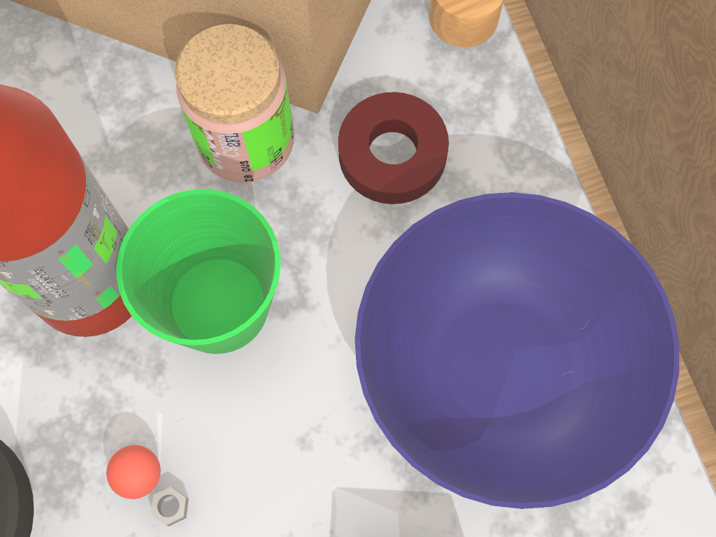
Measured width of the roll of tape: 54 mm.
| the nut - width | 18 mm |
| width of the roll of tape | 54 mm |
